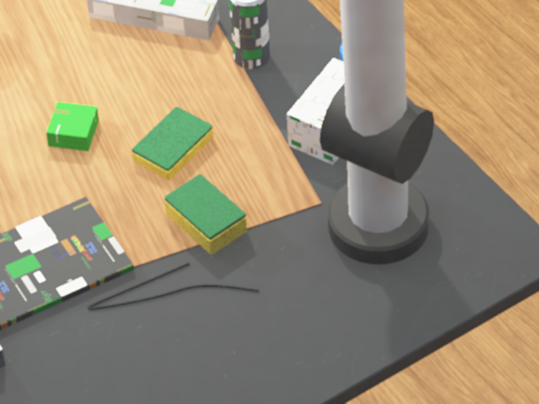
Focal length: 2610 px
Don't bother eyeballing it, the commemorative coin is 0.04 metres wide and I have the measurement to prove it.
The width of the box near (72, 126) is 0.06 metres.
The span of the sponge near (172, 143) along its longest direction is 0.11 metres.
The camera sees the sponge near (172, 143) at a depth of 3.58 metres.
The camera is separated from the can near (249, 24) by 3.64 metres.
